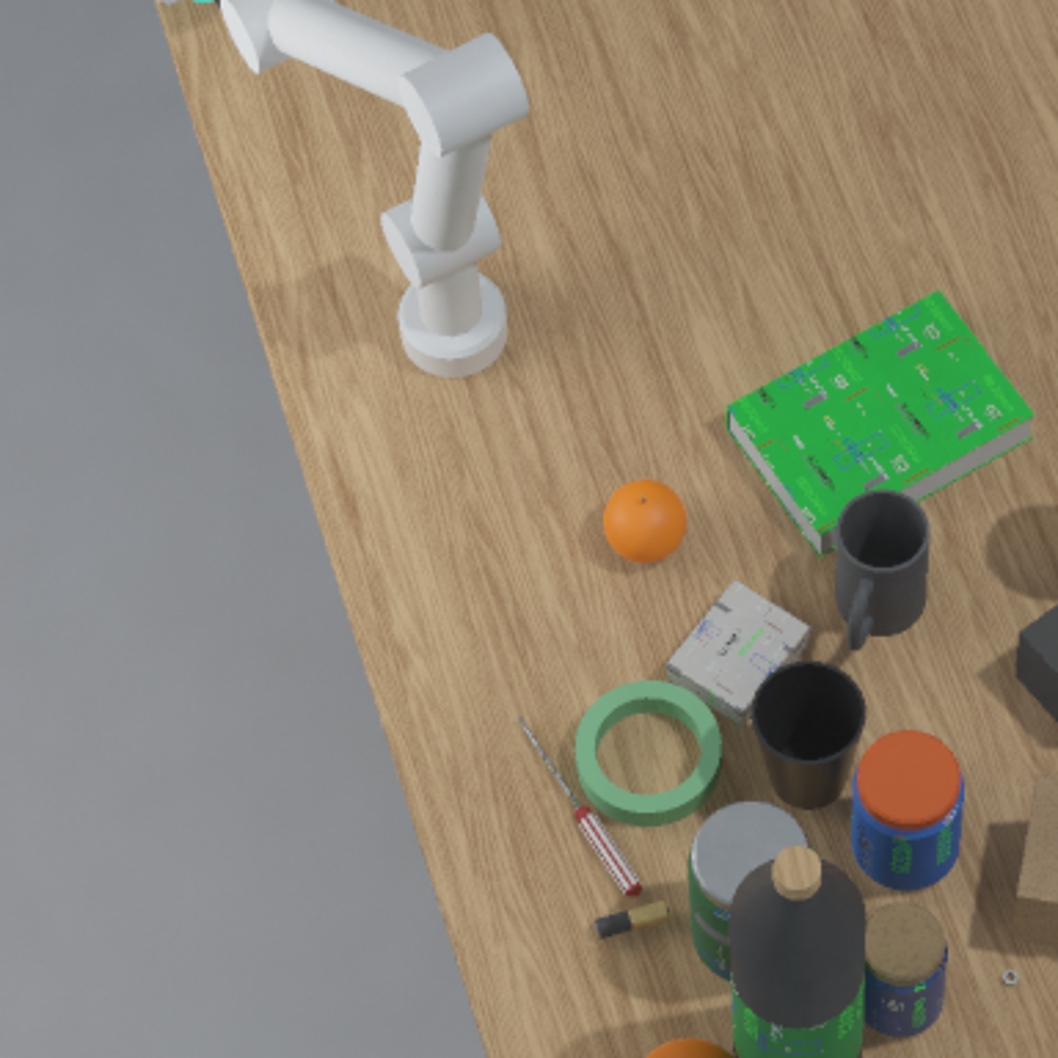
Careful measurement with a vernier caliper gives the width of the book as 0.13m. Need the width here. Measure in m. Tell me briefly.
0.13m wide.
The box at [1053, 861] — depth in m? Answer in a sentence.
The depth is 2.93m.
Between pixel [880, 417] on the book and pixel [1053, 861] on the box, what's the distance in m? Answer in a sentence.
It comes to 0.39m.
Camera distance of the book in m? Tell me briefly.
Depth: 3.15m.
